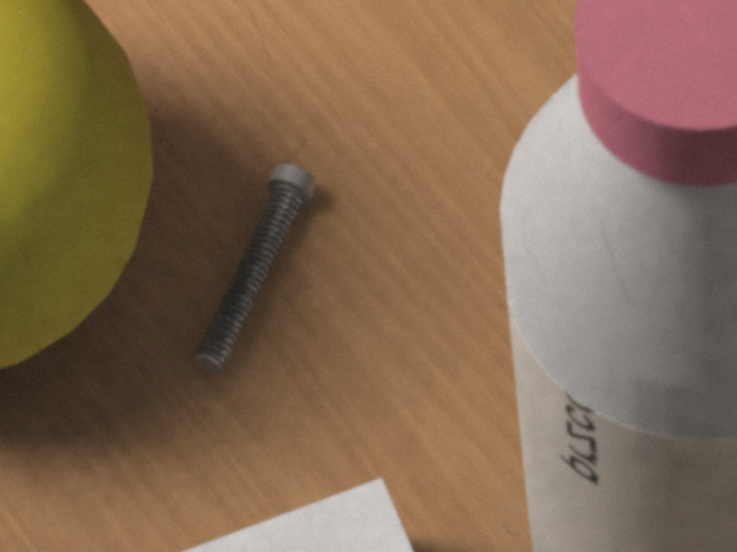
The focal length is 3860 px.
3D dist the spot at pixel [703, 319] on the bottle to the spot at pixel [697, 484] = 0.037 meters
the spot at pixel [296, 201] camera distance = 0.606 meters
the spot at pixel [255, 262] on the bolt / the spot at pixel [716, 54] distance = 0.162 meters
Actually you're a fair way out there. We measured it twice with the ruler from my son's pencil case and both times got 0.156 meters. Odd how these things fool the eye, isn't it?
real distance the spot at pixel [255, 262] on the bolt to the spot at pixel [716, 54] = 0.156 meters
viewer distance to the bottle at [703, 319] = 0.453 meters
